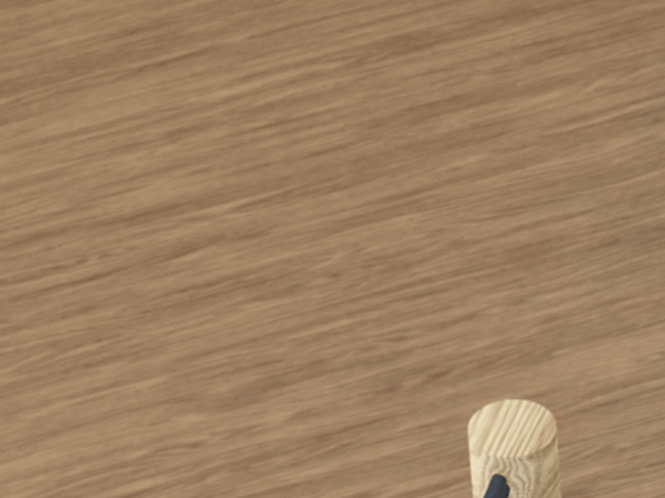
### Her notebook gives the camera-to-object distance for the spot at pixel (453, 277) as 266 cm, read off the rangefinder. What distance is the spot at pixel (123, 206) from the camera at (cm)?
276

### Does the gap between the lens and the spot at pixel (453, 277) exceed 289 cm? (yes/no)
No

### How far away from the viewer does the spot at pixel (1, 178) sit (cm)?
280

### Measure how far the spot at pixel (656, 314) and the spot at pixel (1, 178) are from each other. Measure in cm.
53

